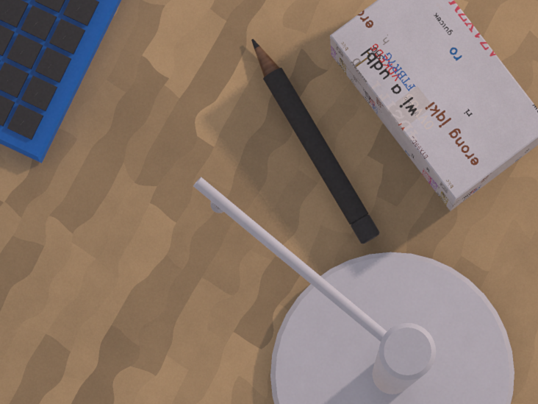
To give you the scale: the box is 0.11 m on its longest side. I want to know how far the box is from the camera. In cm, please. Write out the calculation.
Actual span = 11.0 cm (given)
Edges: (374, 2), (502, 171)
Span in the image = sqrt((502 - 374)^2 + (171 - 2)^2) = 212 px
Focal length: about 2400 px
Distance from the camera = focal length * actual span / span in the image = 2400 * 11.0 / 212 = 124.5 cm
